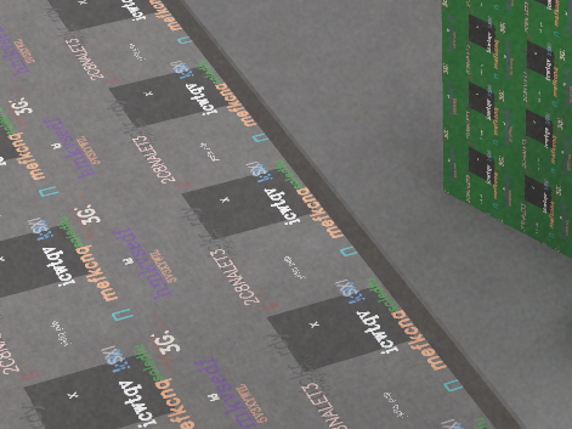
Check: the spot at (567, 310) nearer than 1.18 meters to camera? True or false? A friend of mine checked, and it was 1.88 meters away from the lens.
False
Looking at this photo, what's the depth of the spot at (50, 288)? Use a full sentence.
The spot at (50, 288) has a depth from the camera of 3.66 meters.
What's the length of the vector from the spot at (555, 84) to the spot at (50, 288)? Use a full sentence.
The spot at (555, 84) and the spot at (50, 288) are 1.92 meters apart.
